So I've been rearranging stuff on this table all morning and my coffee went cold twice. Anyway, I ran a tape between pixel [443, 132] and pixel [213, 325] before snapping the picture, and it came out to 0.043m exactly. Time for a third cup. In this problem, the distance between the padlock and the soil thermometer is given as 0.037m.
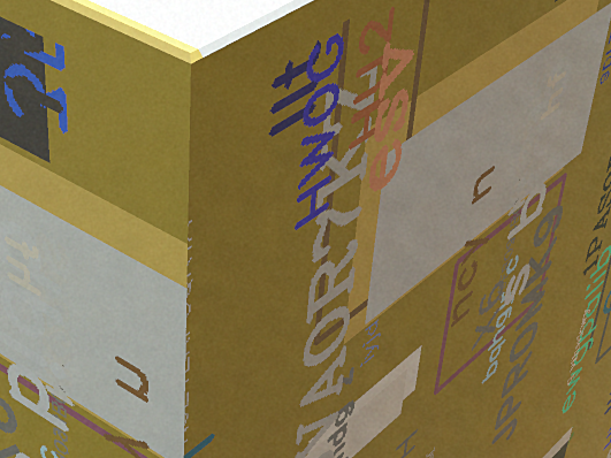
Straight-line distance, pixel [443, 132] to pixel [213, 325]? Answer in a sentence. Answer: It comes to 0.043m.
